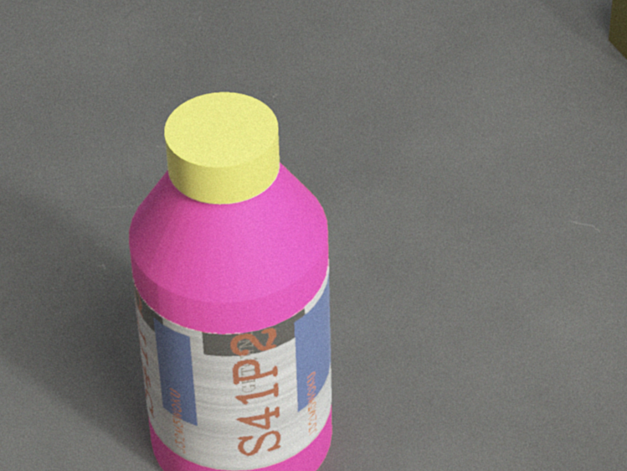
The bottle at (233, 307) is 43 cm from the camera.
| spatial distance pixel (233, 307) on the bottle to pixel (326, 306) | 3 cm. |
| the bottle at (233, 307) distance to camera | 43 cm. |
